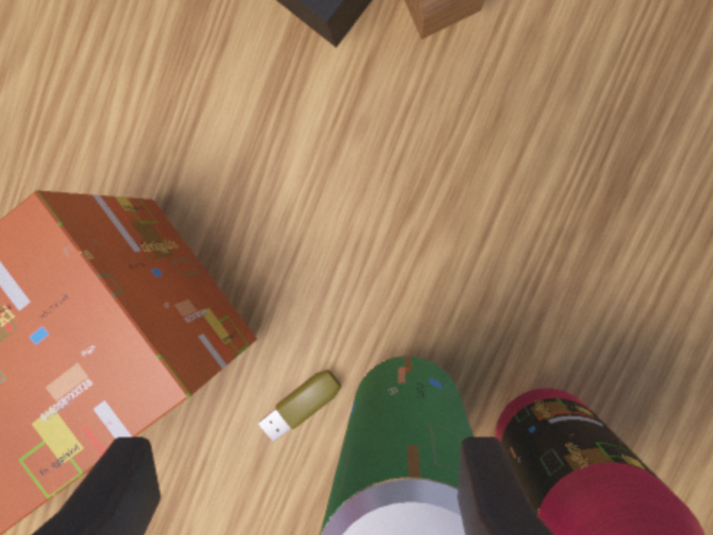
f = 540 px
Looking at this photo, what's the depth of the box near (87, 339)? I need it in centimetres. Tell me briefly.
18.6 centimetres.

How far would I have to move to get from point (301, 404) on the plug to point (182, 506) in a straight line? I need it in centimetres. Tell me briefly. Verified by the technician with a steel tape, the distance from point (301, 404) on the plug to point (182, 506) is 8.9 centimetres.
The answer is 8.9 centimetres.

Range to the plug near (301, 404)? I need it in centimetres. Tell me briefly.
That's 26.7 centimetres.

